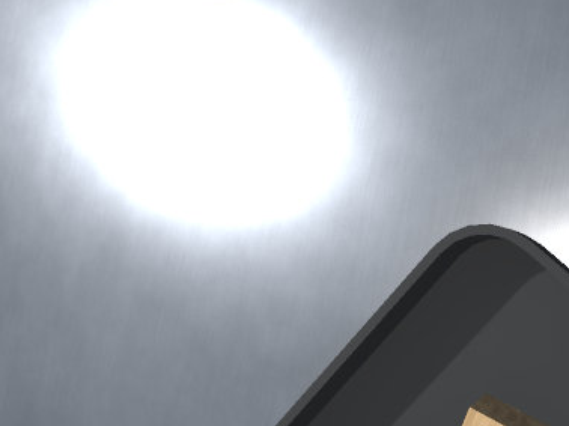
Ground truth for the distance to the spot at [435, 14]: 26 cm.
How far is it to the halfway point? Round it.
13 cm

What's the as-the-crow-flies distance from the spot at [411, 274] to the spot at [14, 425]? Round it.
26 cm

